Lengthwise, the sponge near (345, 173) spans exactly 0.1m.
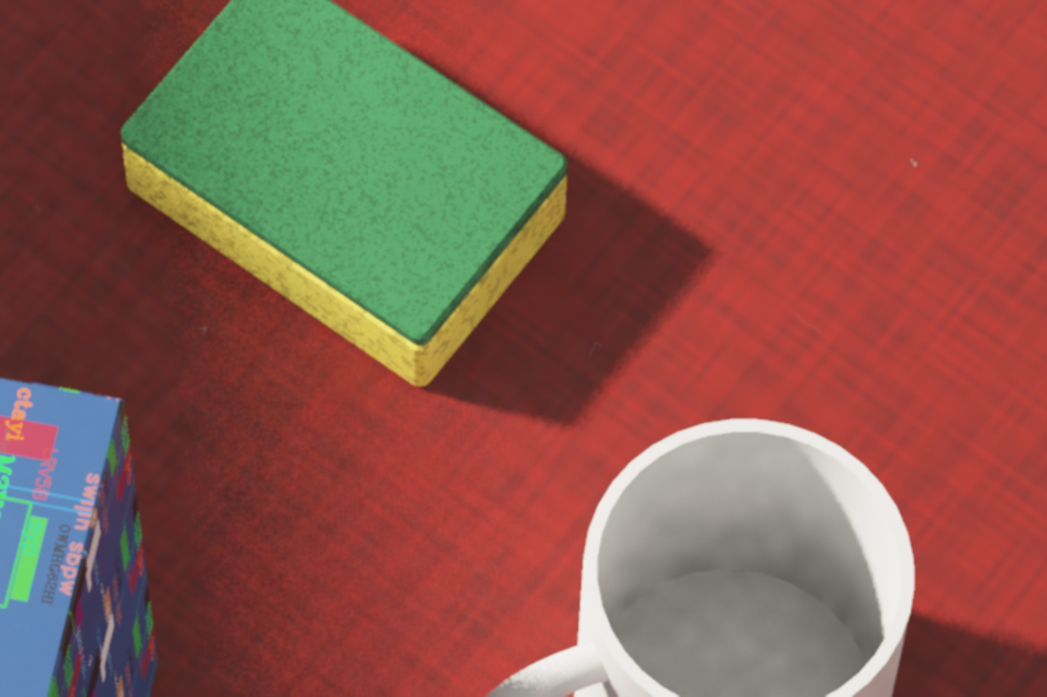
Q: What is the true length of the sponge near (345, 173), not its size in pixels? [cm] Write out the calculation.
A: Real span ≈ 10.0 cm (given)
So the length is 10.0 cm.
